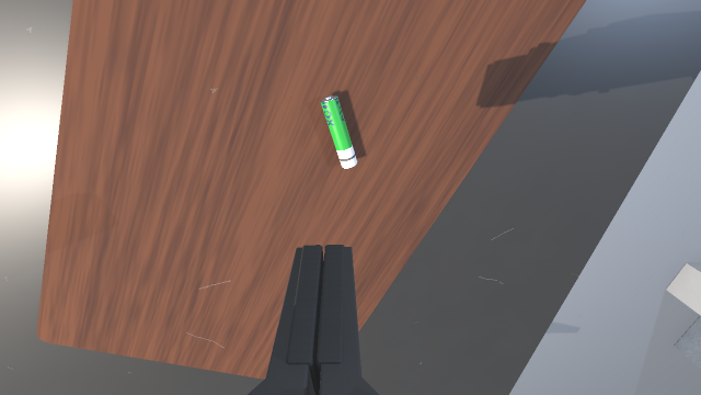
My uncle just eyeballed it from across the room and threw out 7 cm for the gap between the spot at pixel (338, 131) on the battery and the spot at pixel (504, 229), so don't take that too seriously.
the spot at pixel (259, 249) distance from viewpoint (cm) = 24
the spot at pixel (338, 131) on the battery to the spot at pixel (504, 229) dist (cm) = 16
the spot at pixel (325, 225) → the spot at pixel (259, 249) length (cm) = 5
